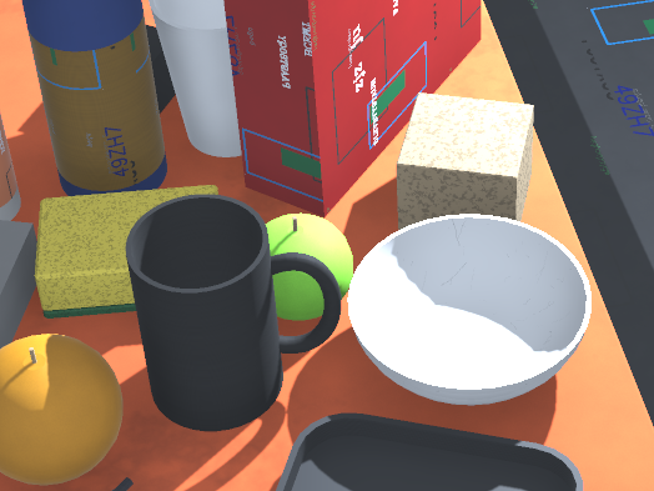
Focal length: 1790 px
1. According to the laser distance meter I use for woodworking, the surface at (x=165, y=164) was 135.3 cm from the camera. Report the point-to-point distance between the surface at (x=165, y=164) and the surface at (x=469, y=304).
Roughly 26.9 cm
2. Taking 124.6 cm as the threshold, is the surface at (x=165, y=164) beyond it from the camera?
Yes
